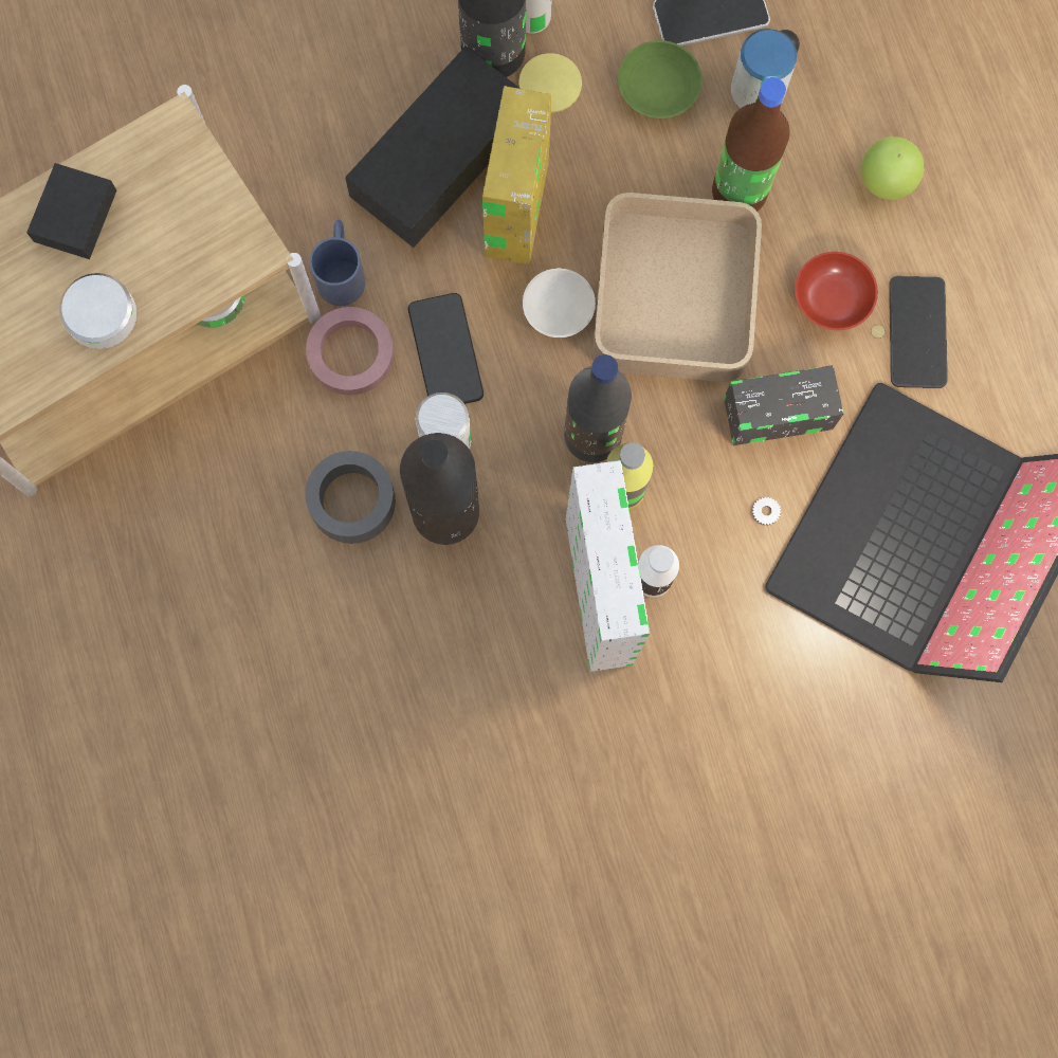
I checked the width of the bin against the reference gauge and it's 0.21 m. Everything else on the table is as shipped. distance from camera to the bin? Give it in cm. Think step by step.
True span ≈ 21.0 cm (given)
Endpoints: (598, 280), (756, 294)
Apparent span = √((756 − 598)² + (294 − 280)²) = 159 px
Focal length ≈ 1700 px
Distance = focal length × true span / apparent span = 1700 × 21.0 / 159 = 224.5 cm
